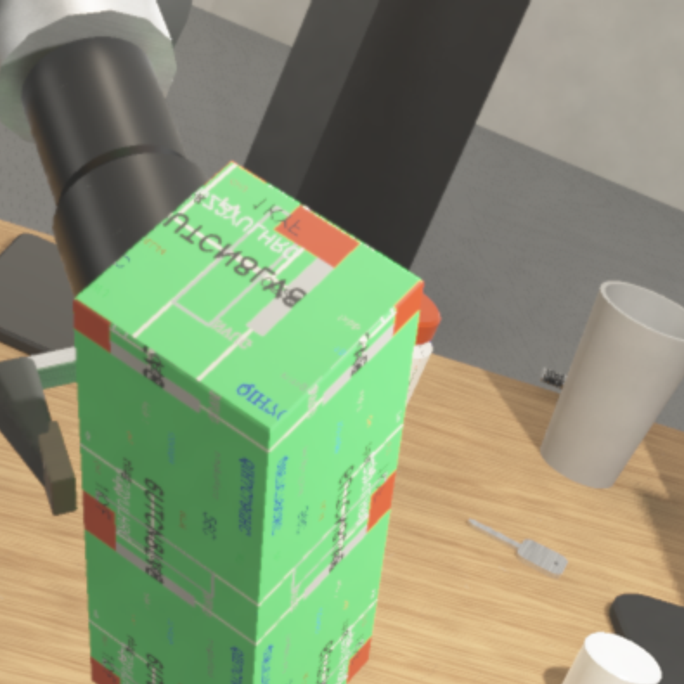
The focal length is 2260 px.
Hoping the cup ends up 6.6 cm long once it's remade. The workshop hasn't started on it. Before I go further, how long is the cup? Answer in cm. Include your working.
Depth ≈ 137.1 cm
Endpoints: (571, 479), (662, 296)
Size in the image = √((662 - 571)² + (479 - 296)²) = 204 px
Real size = depth · size in the image / focal length = 137.1 · 204 / 2260 = 12.4 cm
